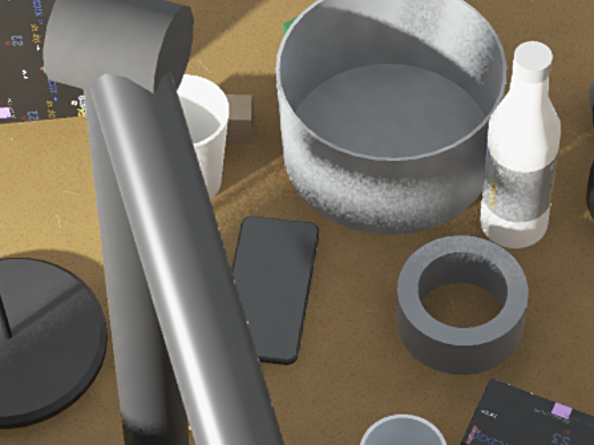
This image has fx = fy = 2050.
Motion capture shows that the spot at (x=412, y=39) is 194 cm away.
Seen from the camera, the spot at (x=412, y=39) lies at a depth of 194 cm.
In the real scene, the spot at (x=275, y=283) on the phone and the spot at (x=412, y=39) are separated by 28 cm, point to point.
